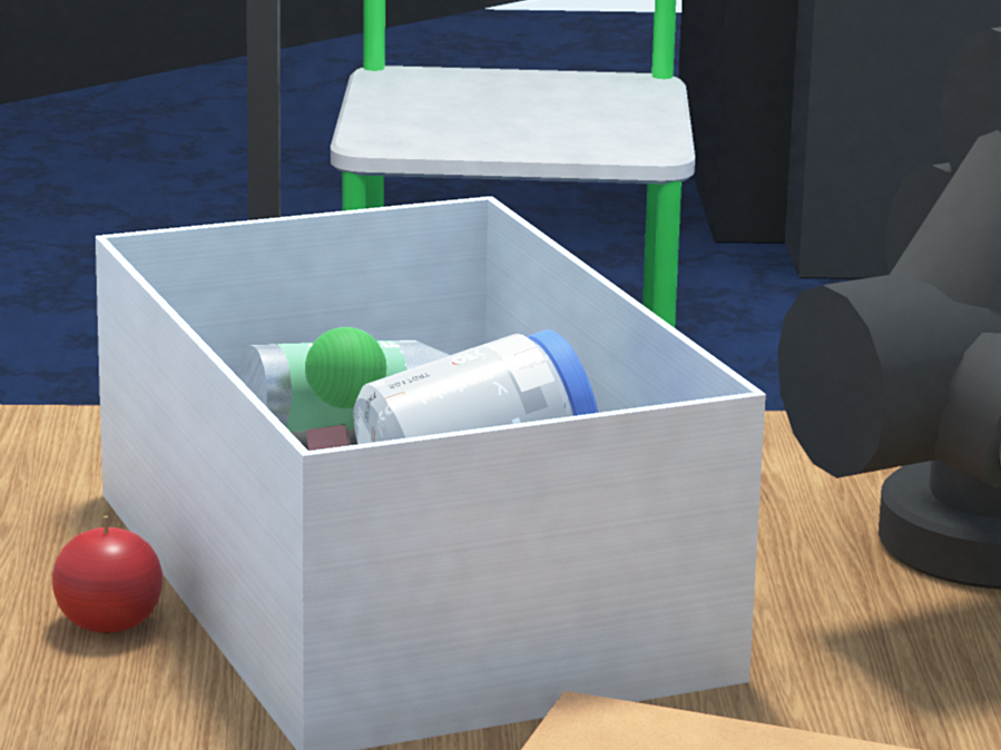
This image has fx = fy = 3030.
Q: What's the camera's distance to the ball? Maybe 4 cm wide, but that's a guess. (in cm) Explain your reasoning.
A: True span: about 4.5 cm
Edges: (314, 393), (372, 337)
Span in the image = sqrt((372 - 314)^2 + (393 - 337)^2) = 81 px
Distance = focal length * true span / span in the image = 3030 * 4.5 / 81 = 168.3 cm
